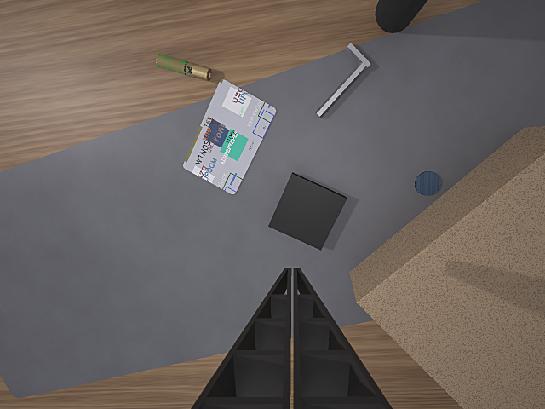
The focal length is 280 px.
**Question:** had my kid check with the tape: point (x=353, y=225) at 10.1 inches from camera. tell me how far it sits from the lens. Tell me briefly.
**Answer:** Depth: 10.1 inches.

